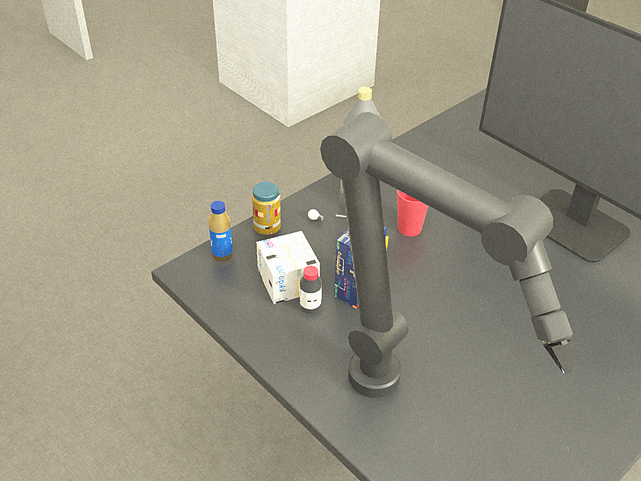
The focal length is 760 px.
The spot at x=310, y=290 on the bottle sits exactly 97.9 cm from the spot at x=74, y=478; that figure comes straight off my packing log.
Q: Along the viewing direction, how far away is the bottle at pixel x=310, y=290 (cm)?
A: 153.5 cm
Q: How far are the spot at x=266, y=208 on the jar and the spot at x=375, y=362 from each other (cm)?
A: 49.9 cm
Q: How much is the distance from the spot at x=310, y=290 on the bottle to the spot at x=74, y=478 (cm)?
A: 97.9 cm
